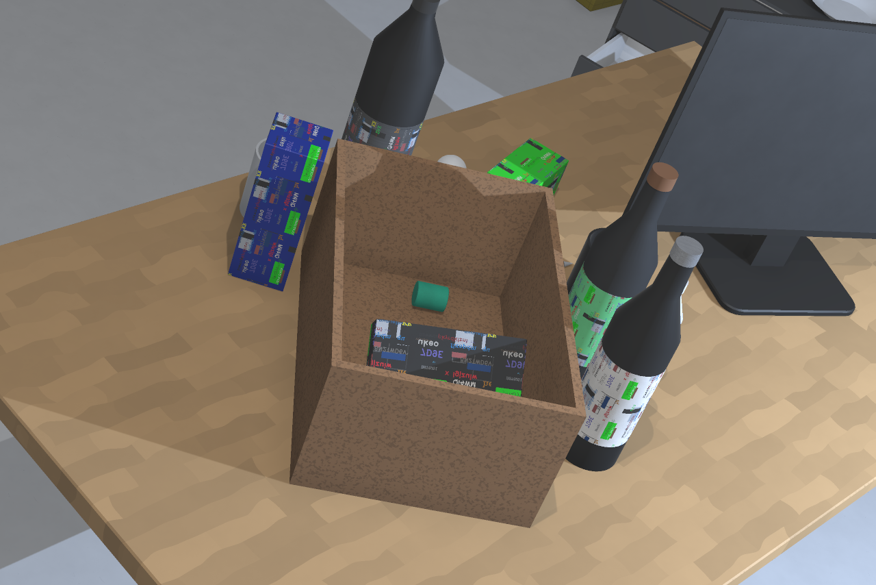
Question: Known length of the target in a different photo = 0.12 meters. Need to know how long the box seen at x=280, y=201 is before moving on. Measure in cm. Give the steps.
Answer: Depth ~ 179.3 cm
Edges: (254, 282), (304, 121)
Size in the image = sqrt((304 - 254)**2 + (282 - 121)**2) = 169 px
Focal length ~ 1580 px
True size = depth * size in the image / focal length = 179.3 * 169 / 1580 = 19.2 cm
